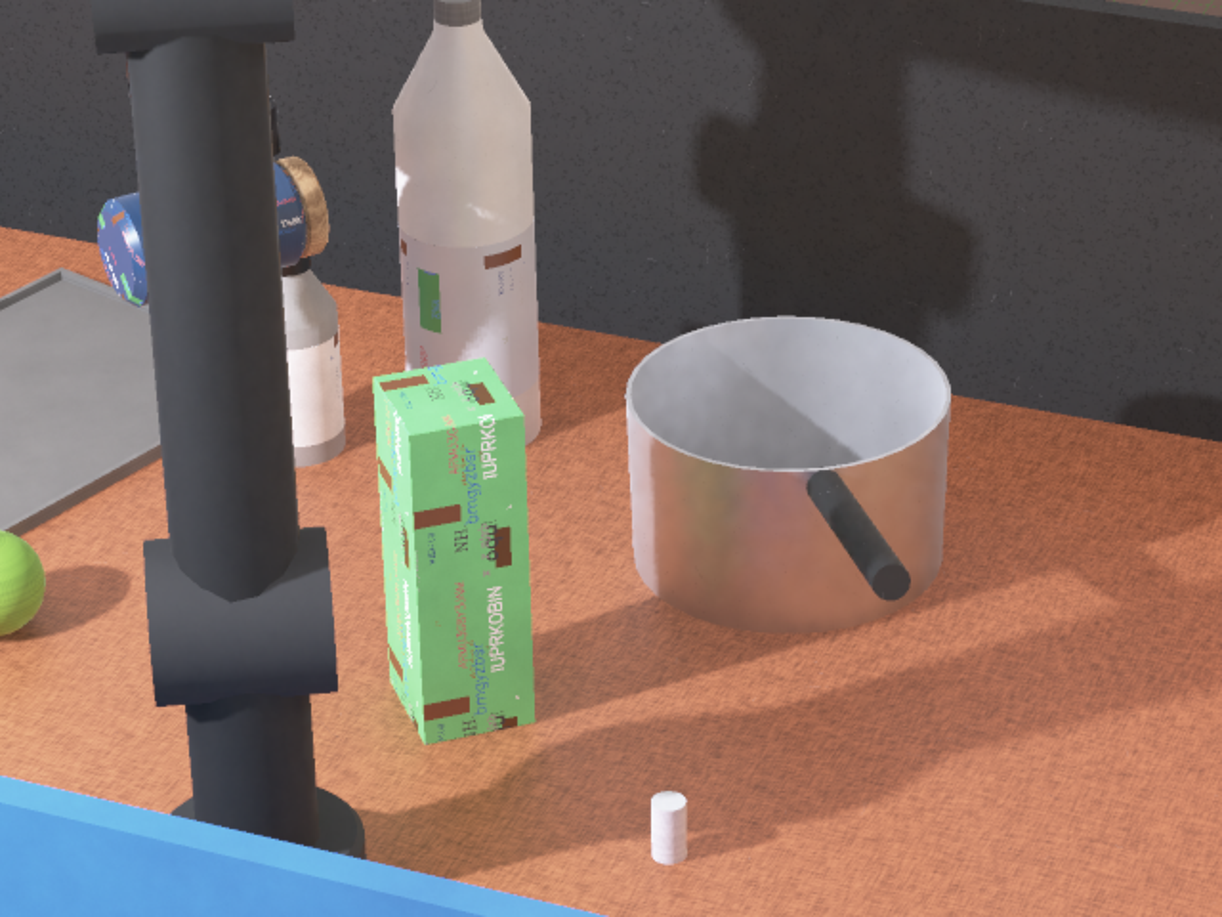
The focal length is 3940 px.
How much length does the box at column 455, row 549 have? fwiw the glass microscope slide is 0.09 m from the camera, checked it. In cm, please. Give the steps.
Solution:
Depth: about 227.8 cm
Edges: (446, 365), (467, 734)
Span in pixels = sqrt((467 - 446)^2 + (734 - 365)^2) = 370 px
True span = depth * span in pixels / focal length = 227.8 * 370 / 3940 = 21.4 cm
